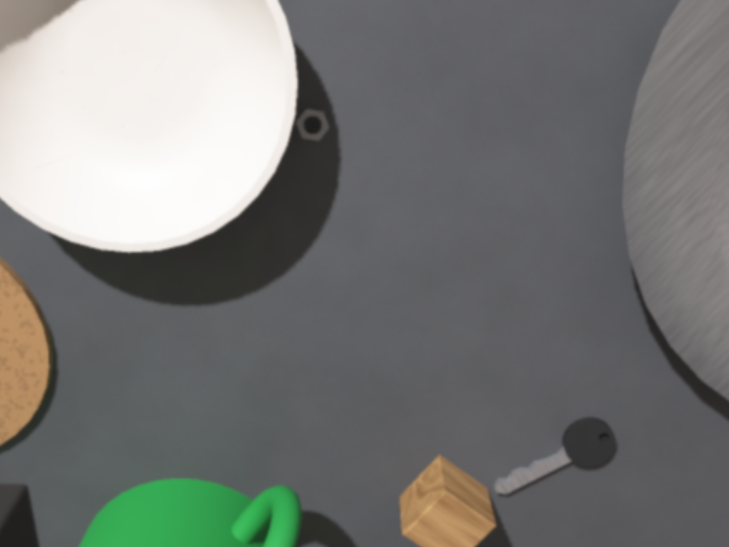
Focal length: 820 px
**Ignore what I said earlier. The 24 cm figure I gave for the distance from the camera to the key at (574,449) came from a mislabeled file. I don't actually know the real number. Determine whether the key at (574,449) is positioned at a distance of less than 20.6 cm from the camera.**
No.

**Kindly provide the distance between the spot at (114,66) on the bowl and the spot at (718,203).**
I get 20.3 cm.

